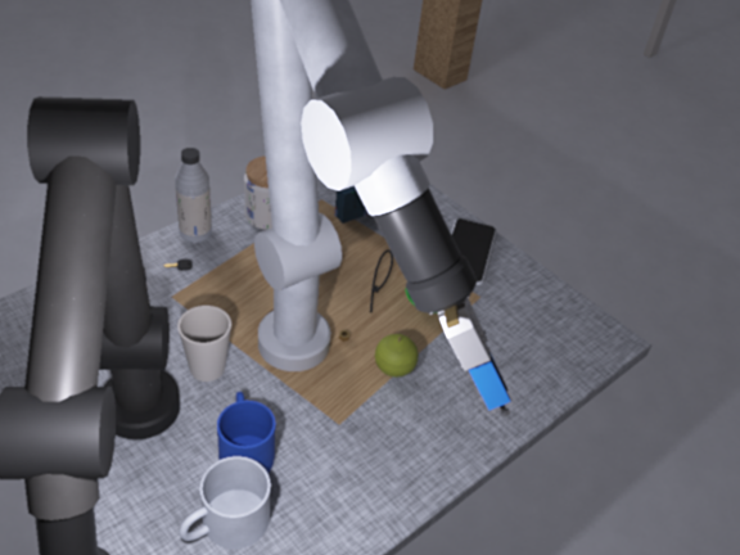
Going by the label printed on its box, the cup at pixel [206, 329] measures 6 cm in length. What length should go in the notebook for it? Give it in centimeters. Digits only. 6
